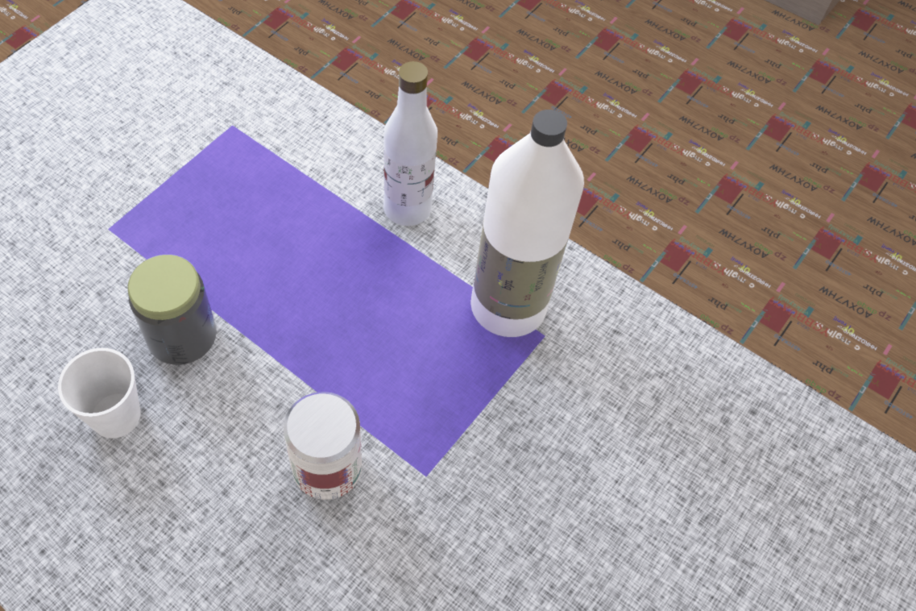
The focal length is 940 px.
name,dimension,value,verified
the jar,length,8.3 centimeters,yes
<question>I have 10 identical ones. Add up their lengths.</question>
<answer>83 centimeters.</answer>
